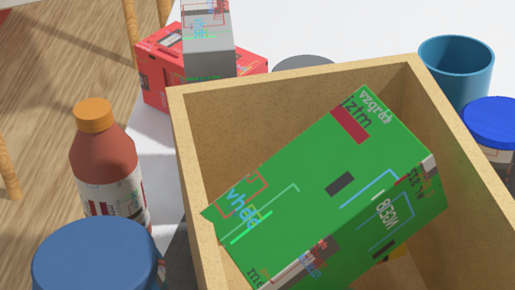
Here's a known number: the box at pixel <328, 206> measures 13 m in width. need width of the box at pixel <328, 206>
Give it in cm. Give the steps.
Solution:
13 m can't be right, so I'll go by the picture.
Distance from the camera ≈ 45.4 cm
Edge pixels: (242, 273), (416, 138)
Size in the image = √((416 - 242)² + (273 - 138)²) = 220 px
Focal length ≈ 770 px
Actual size = distance from the camera × size in the image / focal length = 45.4 × 220 / 770 = 13.0 cm
